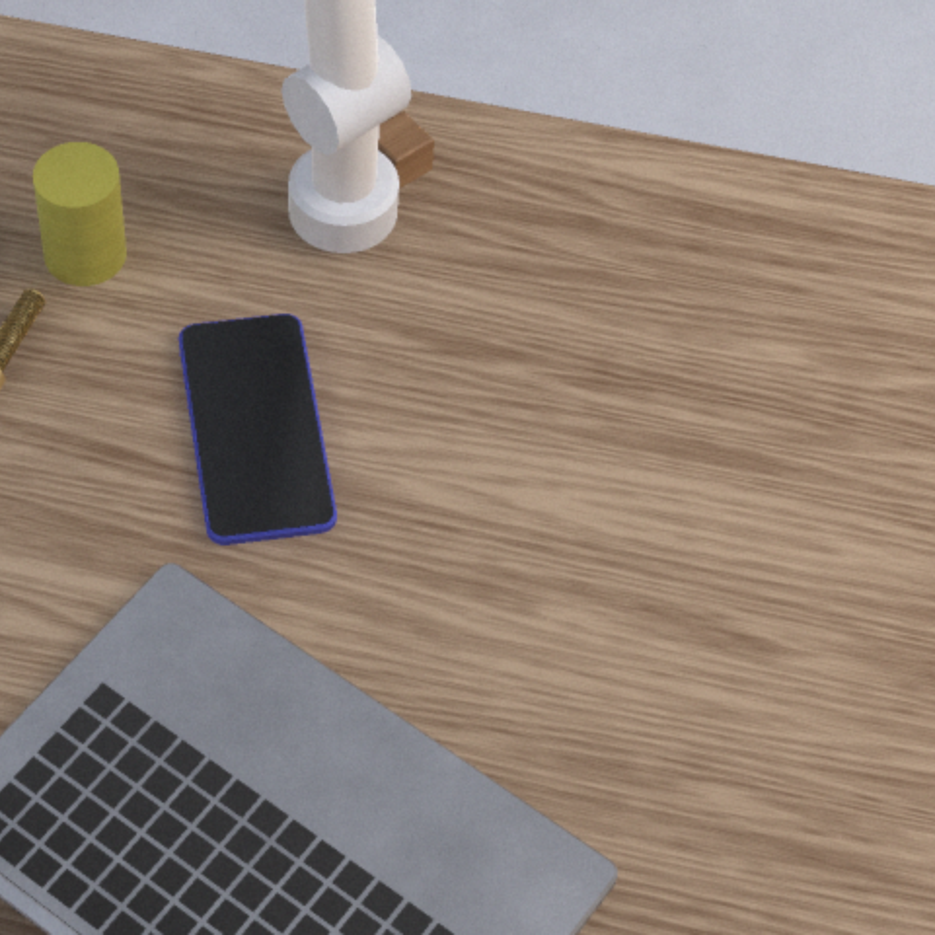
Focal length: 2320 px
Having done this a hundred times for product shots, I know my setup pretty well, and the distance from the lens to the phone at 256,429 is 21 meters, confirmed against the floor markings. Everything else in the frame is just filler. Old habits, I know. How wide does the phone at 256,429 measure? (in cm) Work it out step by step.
21 meters can't be right, so I'll go by the picture.
Depth ≈ 137.1 cm
Edge pixels: (194, 438), (317, 419)
Apparent size = √((317 - 194)² + (438 - 419)²) = 124 px
Real size = depth · apparent size / focal length = 137.1 · 124 / 2320 = 7.3 cm
